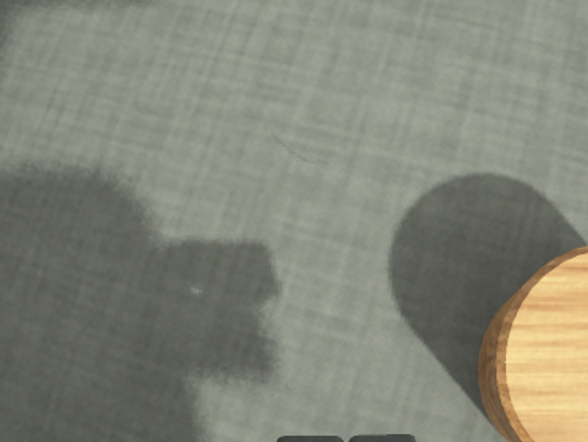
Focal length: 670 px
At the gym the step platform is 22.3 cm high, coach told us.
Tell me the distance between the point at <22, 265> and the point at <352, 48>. 9.8 cm
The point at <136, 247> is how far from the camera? 15.6 cm
